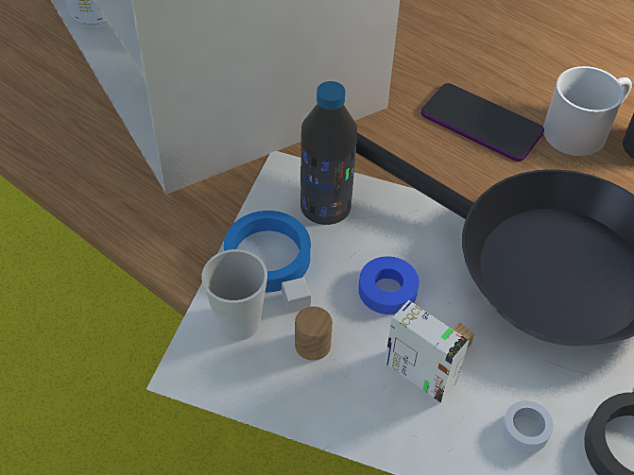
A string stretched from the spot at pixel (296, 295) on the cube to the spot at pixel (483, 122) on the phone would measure 37 cm.
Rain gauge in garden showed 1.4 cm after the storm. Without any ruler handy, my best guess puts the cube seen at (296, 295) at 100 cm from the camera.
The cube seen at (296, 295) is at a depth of 99 cm.
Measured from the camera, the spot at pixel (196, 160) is 109 cm away.
